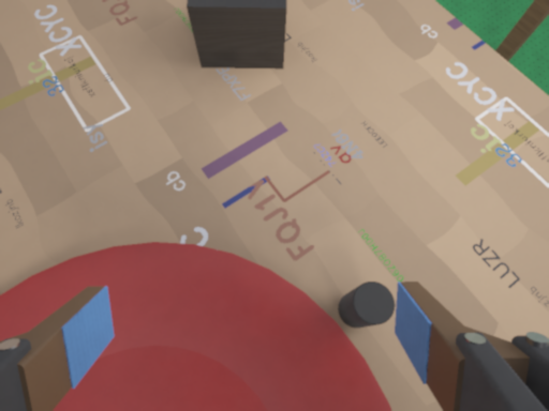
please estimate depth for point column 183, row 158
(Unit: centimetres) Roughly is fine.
about 24 centimetres
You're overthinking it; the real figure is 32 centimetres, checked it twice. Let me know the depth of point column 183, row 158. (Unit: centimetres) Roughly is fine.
32 centimetres
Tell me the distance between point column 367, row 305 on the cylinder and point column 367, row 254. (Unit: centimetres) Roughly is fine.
about 7 centimetres
